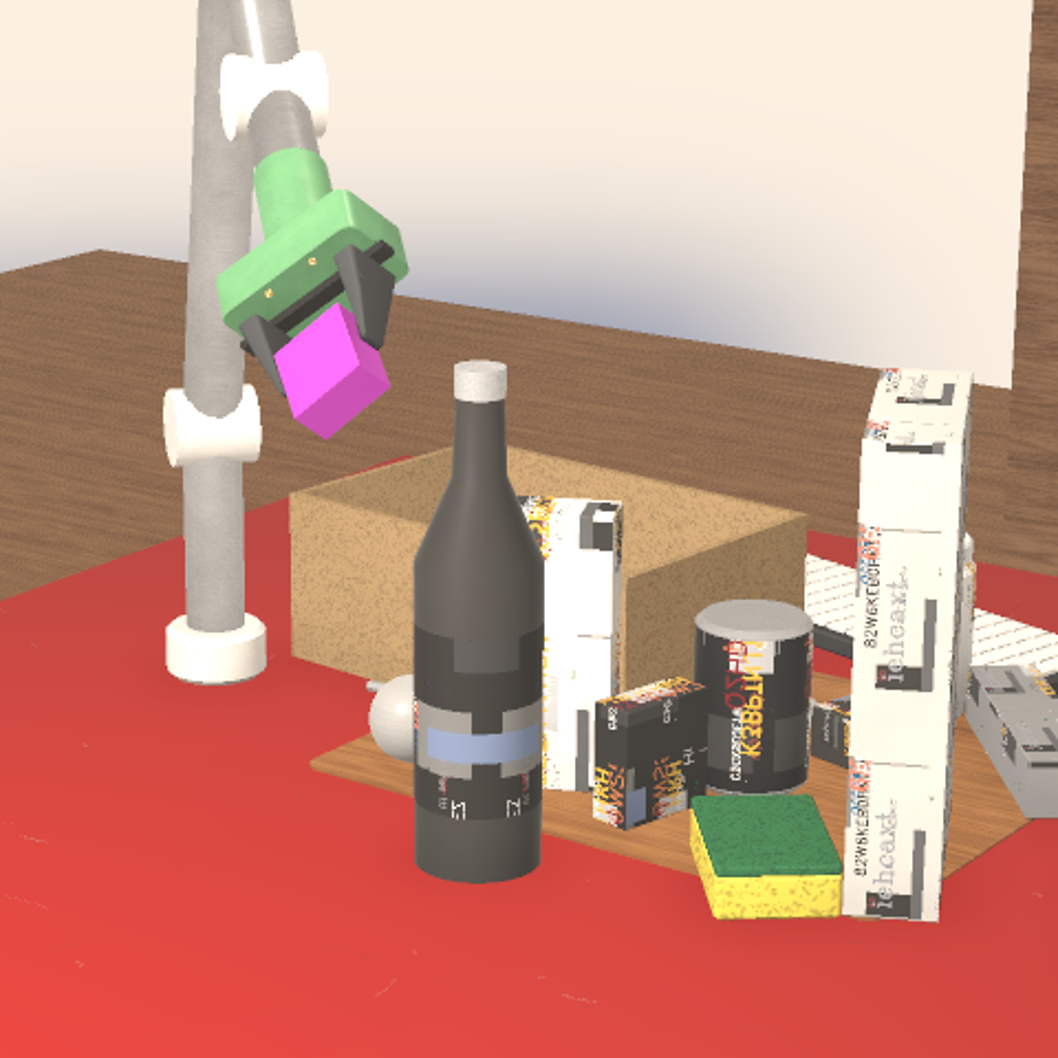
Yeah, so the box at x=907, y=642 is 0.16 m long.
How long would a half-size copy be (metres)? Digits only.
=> 0.08
